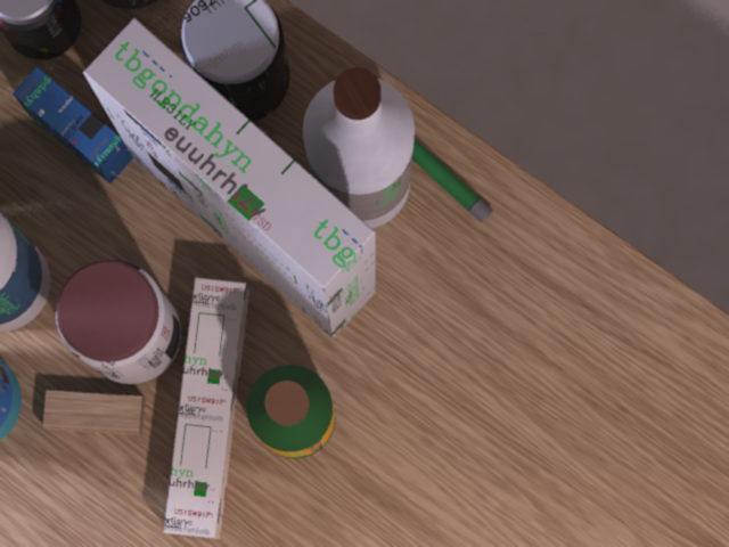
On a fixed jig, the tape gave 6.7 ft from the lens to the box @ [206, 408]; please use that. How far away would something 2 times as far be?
That comes to 13.4 ft.
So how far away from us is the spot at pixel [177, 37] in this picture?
Depth: 7.1 ft.
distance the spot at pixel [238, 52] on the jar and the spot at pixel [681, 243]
It comes to 4.1 ft.
